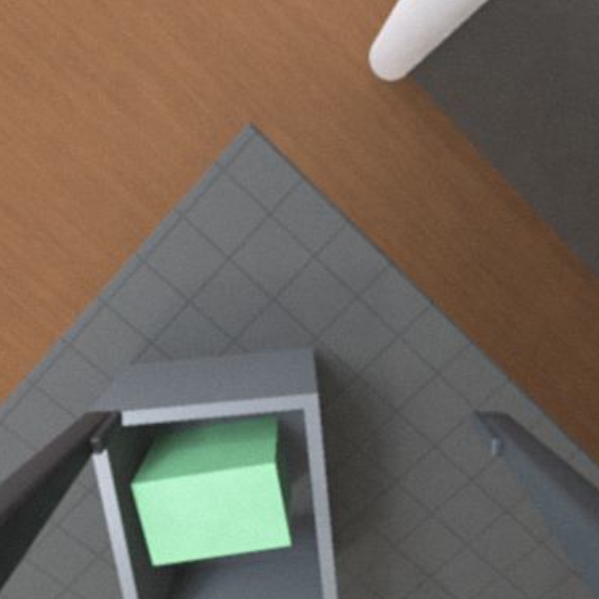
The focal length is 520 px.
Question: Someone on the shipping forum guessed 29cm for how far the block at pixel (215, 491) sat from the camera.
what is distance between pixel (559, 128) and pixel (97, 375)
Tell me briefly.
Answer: Measured point to point, pixel (559, 128) and pixel (97, 375) are 72.9cm apart.

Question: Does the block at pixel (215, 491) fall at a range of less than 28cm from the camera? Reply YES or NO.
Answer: YES

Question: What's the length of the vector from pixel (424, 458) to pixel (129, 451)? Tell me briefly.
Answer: The Euclidean distance from pixel (424, 458) to pixel (129, 451) measures 15.9cm.

